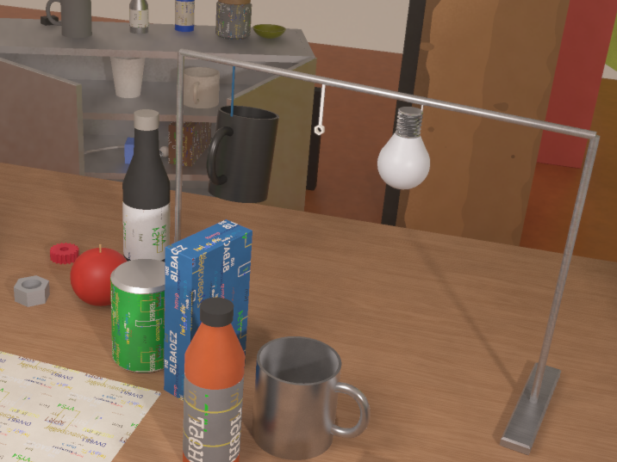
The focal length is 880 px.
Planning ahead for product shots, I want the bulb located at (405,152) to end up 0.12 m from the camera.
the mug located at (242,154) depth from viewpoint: 1.012 m
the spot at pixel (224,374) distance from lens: 0.784 m
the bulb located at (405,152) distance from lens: 0.898 m
